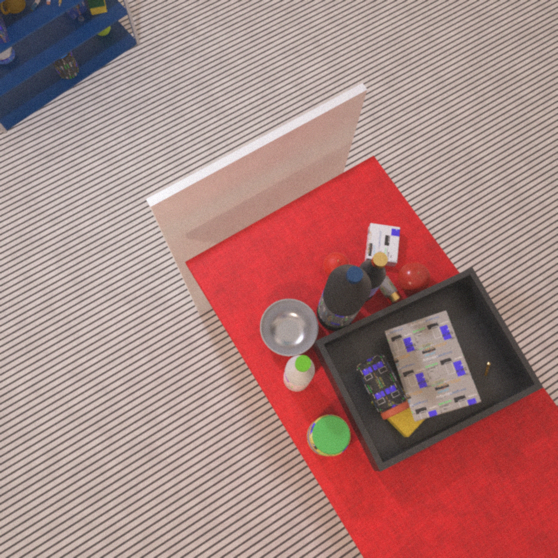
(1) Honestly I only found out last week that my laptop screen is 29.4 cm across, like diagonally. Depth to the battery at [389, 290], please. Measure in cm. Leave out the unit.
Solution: 136.7
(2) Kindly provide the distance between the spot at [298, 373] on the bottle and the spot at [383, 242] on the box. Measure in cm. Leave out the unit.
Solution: 42.5
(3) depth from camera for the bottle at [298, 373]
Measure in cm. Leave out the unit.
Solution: 114.7
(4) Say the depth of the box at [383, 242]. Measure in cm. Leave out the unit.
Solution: 140.2
